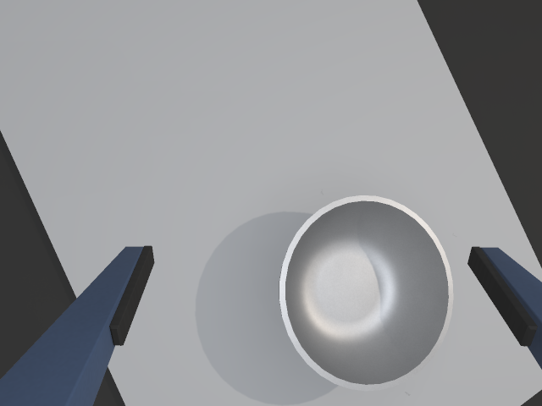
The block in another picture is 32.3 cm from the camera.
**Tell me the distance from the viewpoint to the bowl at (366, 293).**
25.8 cm.

